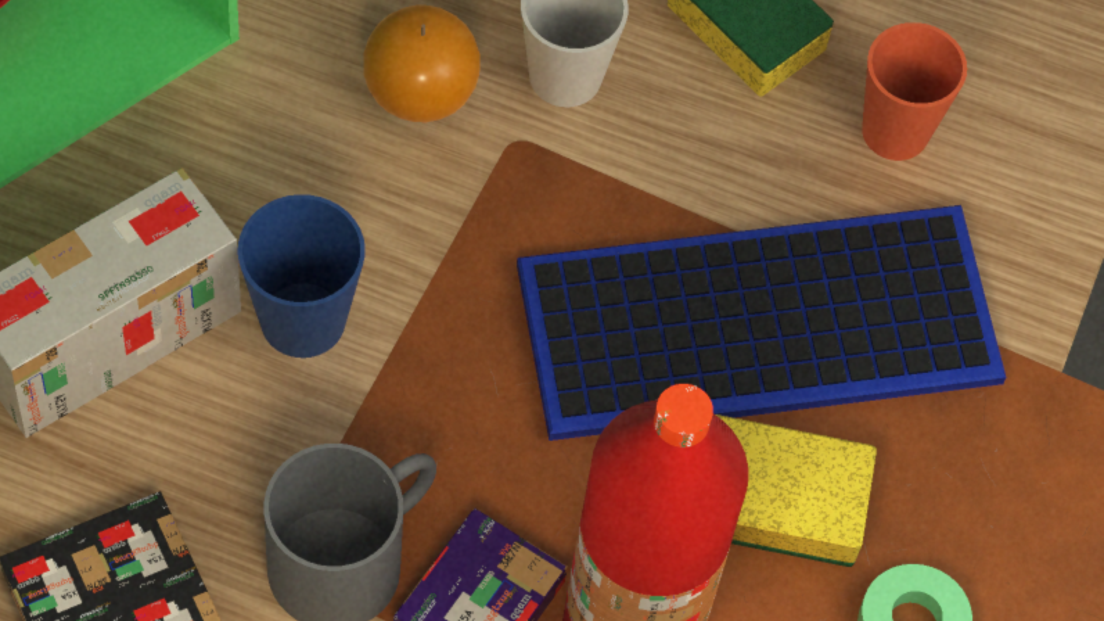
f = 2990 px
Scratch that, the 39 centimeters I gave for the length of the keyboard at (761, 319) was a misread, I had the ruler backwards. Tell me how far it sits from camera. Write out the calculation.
Actual size: about 30.1 cm
Edges: (532, 349), (983, 293)
Size in pixels = sqrt((983 - 532)^2 + (349 - 293)^2) = 454 px
Distance from the camera = focal length * actual size / size in pixels = 2990 * 30.1 / 454 = 198.2 cm
